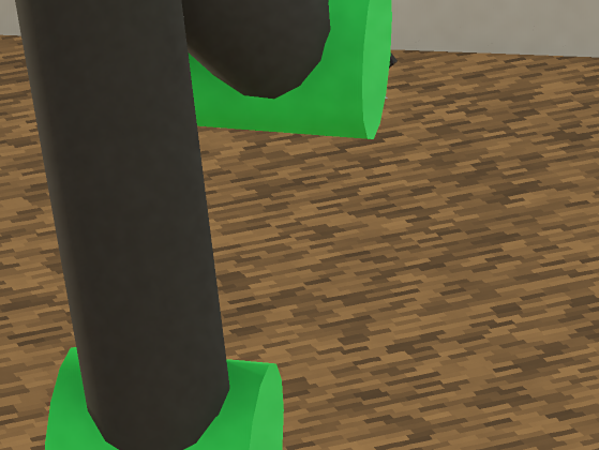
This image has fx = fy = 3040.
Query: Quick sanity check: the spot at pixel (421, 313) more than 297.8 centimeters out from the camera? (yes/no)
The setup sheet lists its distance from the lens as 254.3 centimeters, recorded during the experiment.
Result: No.
